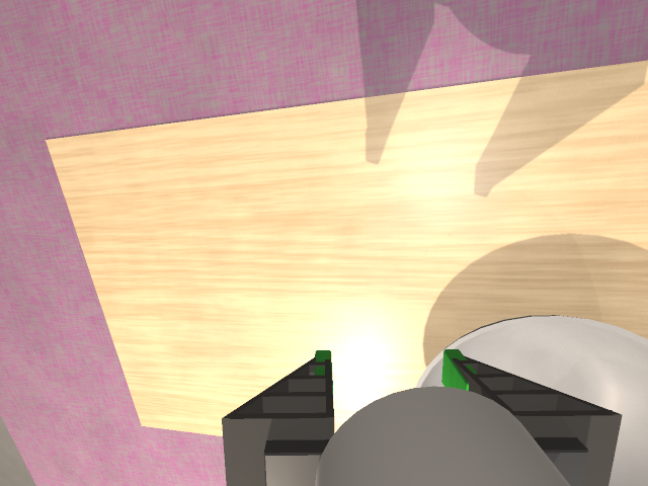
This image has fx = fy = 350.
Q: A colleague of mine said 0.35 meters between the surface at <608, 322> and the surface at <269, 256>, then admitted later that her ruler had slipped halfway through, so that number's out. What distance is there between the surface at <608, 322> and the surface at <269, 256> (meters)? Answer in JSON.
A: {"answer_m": 0.22}
